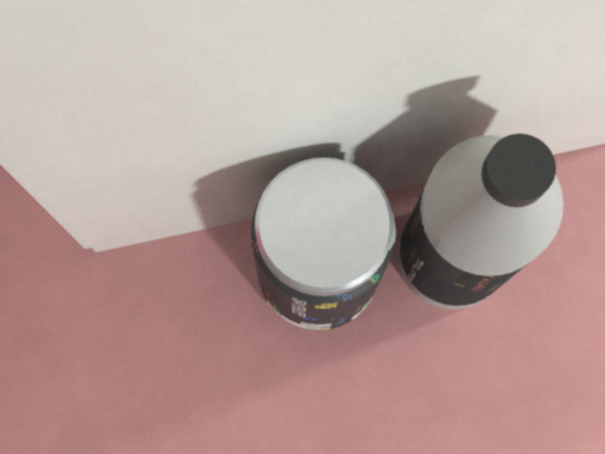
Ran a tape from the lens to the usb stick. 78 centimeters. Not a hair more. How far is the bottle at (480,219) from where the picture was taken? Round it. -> It's about 46 centimeters away.
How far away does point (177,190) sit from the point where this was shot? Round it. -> It's roughly 53 centimeters from the lens.
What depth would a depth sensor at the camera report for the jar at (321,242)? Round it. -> Approximately 49 centimeters.
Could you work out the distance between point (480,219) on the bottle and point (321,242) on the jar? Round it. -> My estimate is 8 centimeters.
